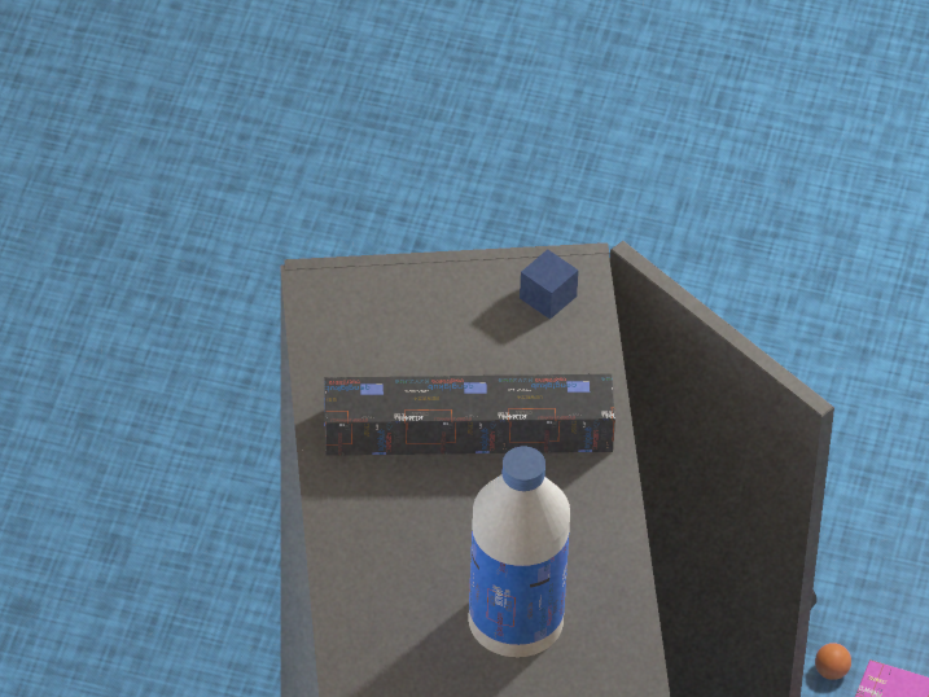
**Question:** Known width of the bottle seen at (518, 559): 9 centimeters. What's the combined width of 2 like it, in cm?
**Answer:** 18 centimeters

